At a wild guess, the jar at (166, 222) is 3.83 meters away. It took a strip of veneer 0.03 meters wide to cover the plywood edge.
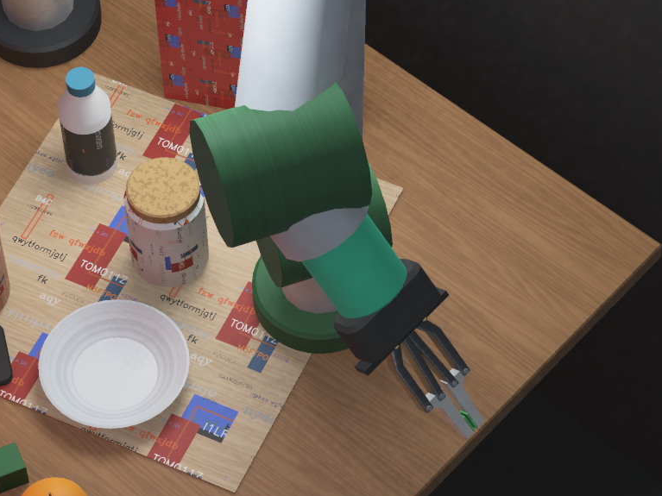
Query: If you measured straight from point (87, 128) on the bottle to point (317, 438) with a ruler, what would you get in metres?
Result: 0.41
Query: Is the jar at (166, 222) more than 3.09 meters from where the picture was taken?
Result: no
